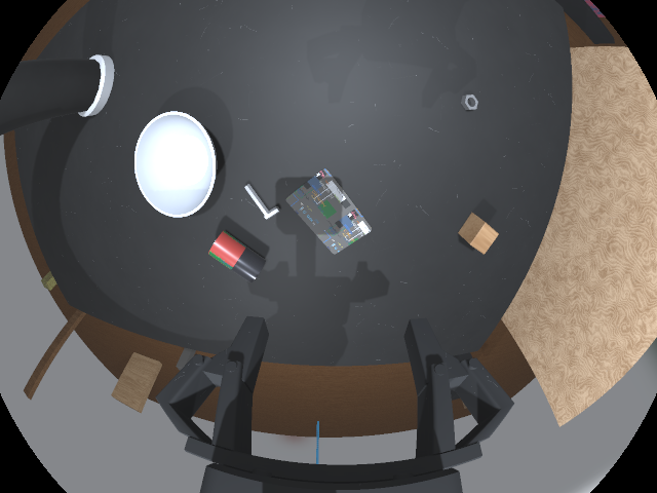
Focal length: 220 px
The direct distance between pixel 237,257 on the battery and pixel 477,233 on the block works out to 26.9 centimeters.
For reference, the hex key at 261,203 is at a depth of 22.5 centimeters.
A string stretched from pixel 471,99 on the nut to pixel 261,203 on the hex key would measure 25.4 centimeters.
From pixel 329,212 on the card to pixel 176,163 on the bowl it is 18.4 centimeters.
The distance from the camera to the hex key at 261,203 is 22.5 centimeters.
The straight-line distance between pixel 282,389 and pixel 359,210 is 224.8 centimeters.
